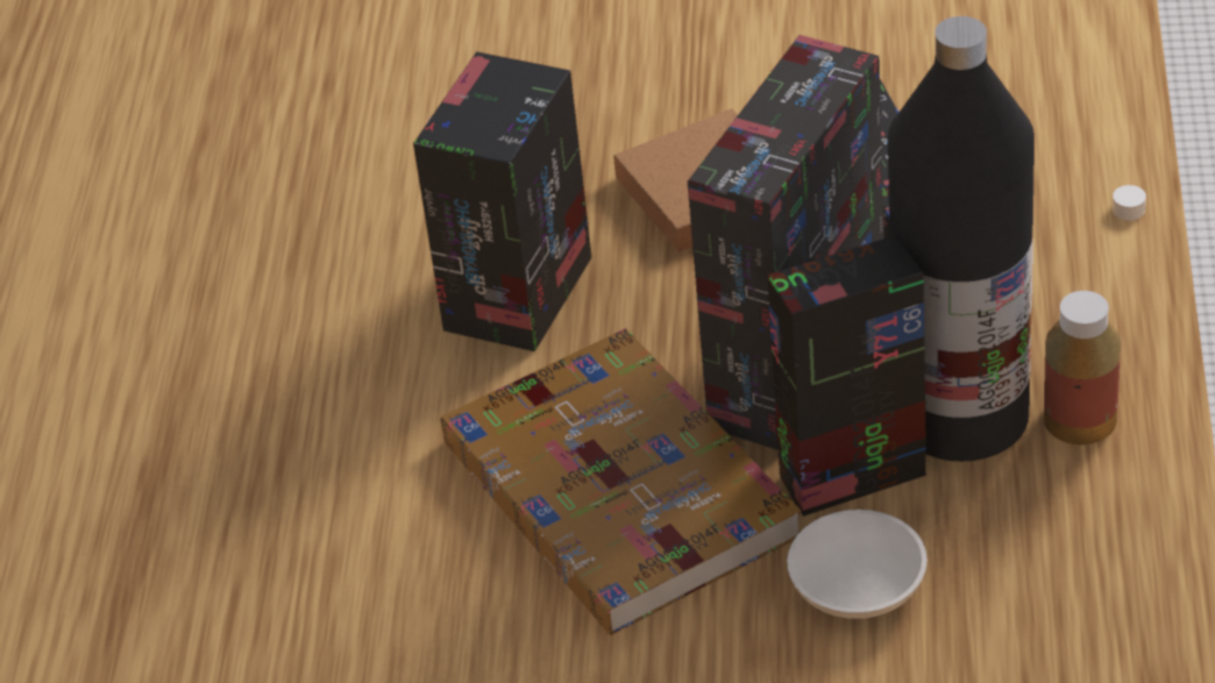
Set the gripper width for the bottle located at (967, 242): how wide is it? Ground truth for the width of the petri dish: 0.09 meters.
Around 0.08 meters across.

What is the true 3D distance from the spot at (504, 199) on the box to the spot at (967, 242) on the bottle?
I get 0.32 meters.

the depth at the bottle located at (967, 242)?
That's 1.86 meters.

